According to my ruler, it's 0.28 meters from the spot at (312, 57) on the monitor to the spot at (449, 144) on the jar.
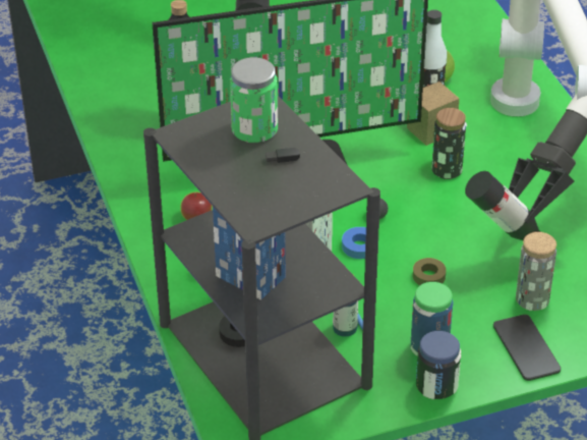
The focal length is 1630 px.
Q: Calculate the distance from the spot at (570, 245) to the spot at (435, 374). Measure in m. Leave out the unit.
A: 0.42
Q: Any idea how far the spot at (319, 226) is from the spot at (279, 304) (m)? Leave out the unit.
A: 0.28
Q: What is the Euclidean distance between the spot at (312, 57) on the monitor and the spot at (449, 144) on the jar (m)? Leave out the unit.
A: 0.28
